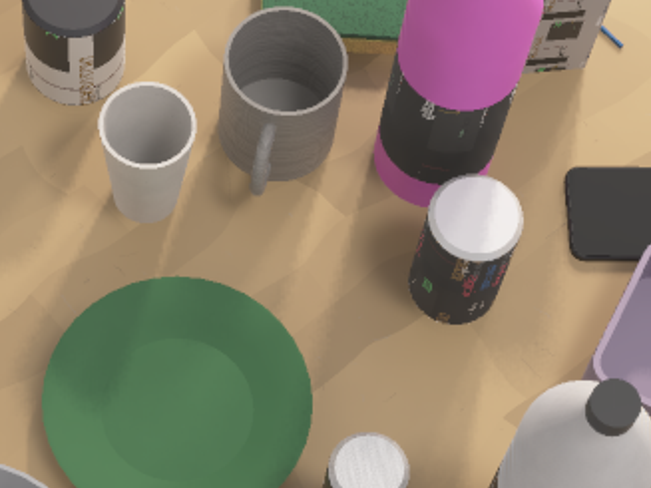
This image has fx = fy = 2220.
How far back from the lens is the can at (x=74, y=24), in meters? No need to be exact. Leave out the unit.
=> 1.6
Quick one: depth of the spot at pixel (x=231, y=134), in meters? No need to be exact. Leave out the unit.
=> 1.6
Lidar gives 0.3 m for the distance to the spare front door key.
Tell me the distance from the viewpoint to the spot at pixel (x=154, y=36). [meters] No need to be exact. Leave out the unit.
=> 1.7
